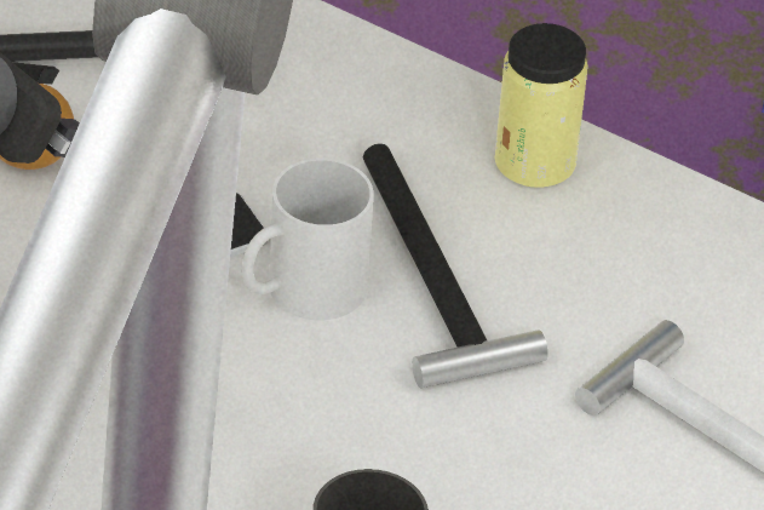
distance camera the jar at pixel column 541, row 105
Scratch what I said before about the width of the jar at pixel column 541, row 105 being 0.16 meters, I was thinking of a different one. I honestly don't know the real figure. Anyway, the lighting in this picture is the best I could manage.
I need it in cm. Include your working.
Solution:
Real span ≈ 7.0 cm
Opposite edges: (500, 101), (582, 109)
Span in the image = √((582 − 500)² + (109 − 101)²) = 82 px
Focal length ≈ 3560 px
Distance = focal length × real span ÷ span in the image = 3560 × 7.0 ÷ 82 = 303.9 cm
